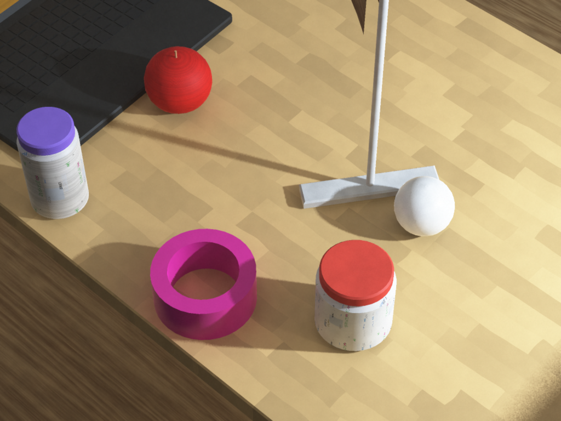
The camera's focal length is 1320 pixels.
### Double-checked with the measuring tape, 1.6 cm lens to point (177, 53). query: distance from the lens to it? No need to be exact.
It looks closer to 1.6 m, so I'd double-check that 1.6 cm.

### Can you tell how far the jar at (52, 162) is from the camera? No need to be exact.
The camera is 1.4 m from the jar at (52, 162).

